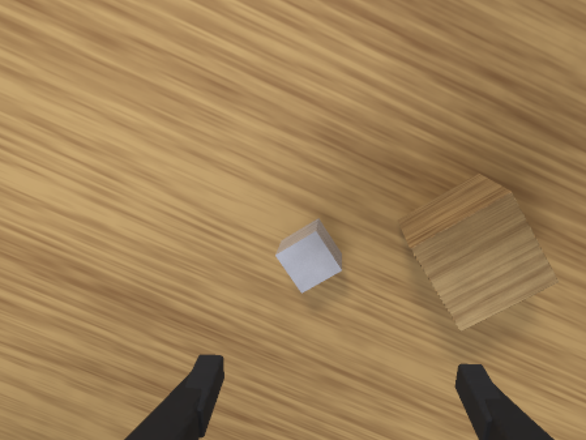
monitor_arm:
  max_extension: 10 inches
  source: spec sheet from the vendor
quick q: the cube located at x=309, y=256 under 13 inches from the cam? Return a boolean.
True
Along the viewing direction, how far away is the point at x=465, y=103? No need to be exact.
10 inches
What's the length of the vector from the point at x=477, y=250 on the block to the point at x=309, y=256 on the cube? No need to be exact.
4 inches
